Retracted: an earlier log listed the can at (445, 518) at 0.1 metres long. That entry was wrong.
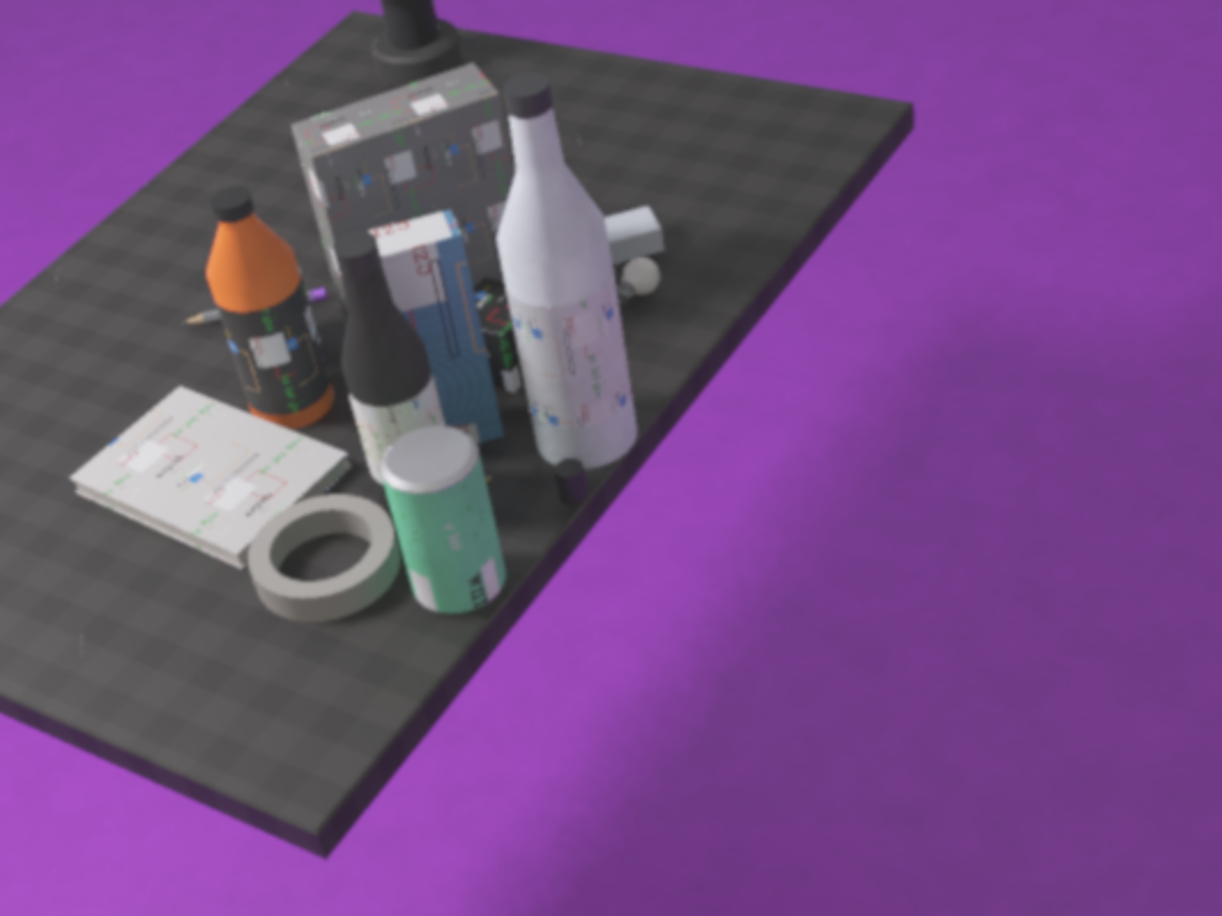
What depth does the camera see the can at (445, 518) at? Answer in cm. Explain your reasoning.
Actual size ≈ 13.3 cm
Endpoints: (421, 428), (467, 611)
Size in the image = √((467 − 421)² + (611 − 428)²) = 189 px
Focal length ≈ 1900 px
Depth = focal length × actual size / size in the image = 1900 × 13.3 / 189 = 133.7 cm
